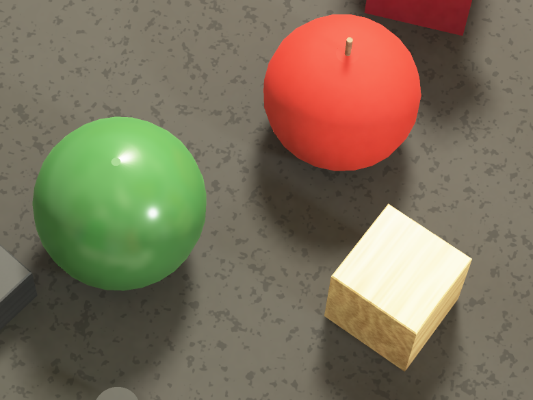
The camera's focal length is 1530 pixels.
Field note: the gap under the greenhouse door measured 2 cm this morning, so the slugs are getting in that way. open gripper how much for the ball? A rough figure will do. Around 7 cm across.
